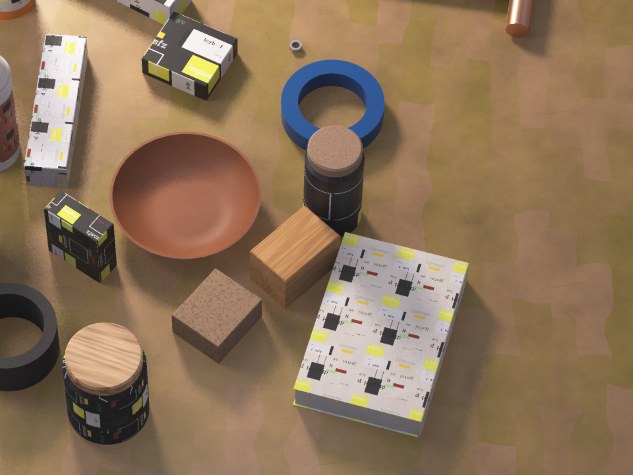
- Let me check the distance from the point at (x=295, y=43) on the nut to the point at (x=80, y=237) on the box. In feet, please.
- about 1.3 ft
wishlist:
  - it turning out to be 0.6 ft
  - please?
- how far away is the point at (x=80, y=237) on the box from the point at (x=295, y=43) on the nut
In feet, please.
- about 1.3 ft
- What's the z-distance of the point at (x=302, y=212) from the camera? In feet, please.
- about 9.6 ft
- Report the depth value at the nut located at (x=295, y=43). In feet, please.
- about 10.2 ft
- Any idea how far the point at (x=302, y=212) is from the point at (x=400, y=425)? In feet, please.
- about 0.8 ft
